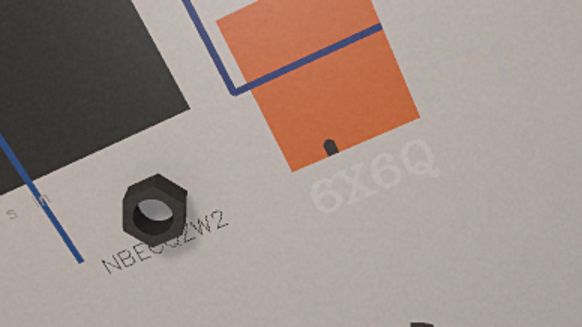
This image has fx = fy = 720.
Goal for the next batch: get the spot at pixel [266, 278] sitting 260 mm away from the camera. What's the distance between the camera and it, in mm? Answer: 207
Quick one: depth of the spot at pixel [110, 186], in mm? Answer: 195
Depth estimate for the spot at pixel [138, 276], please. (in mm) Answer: 206
